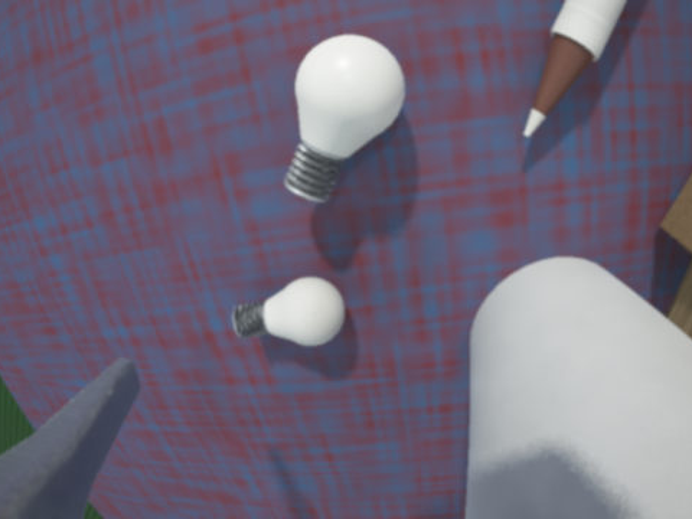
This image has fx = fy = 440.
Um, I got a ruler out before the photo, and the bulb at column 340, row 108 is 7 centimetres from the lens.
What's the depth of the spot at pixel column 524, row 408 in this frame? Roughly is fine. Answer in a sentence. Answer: The depth is 6 centimetres.
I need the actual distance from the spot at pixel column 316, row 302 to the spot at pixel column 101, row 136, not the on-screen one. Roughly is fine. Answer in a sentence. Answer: I get 7 centimetres.
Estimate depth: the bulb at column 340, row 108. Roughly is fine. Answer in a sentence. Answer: No need to estimate: it's 7 centimetres.
